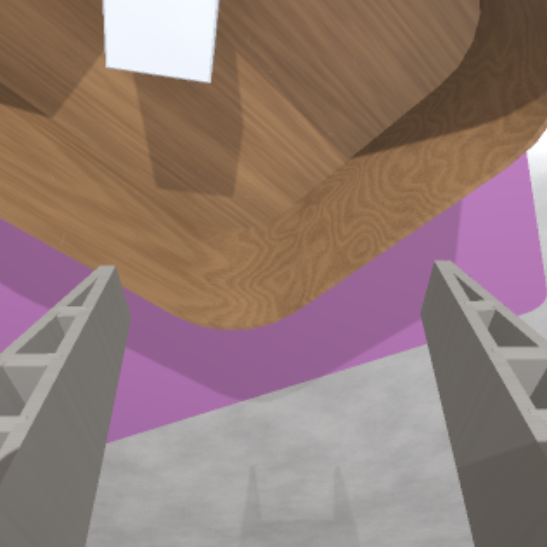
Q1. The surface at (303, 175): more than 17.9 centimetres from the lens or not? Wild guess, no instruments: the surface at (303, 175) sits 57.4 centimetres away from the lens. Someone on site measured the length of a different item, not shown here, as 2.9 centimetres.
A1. yes

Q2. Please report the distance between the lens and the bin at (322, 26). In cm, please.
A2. 22.1 centimetres

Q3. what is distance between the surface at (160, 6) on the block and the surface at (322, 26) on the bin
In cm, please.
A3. 8.2 centimetres

